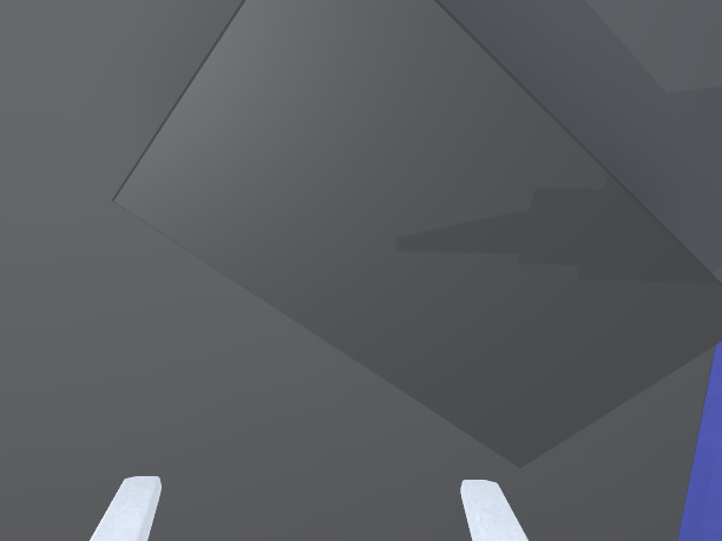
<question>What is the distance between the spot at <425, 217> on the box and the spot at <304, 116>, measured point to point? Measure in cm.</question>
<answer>roughly 5.3 cm</answer>
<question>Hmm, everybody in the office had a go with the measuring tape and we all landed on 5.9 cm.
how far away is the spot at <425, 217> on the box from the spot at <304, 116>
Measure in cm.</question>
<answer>5.9 cm</answer>
